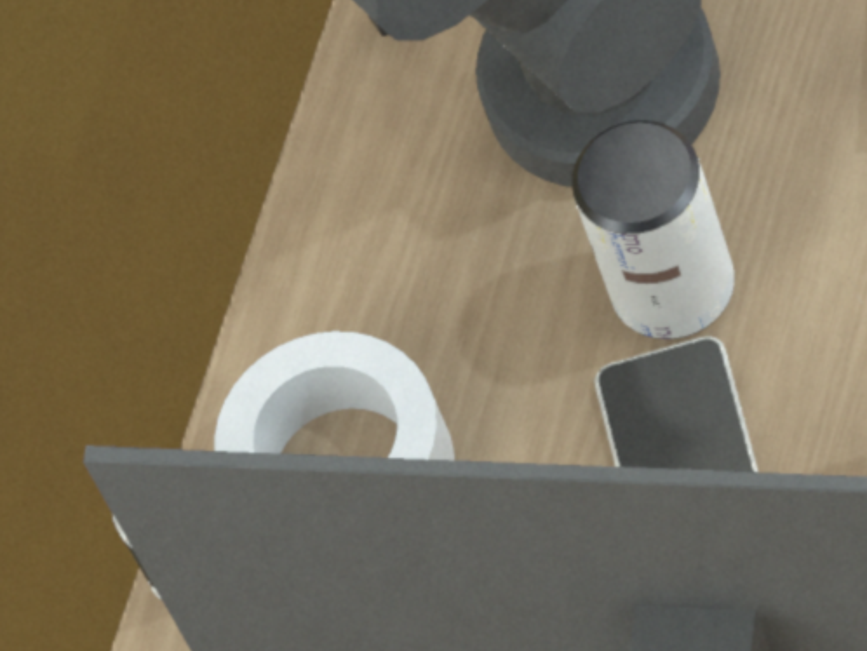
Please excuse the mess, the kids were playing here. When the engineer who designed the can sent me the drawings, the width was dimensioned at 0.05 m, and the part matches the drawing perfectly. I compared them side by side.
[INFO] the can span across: 0.05 m
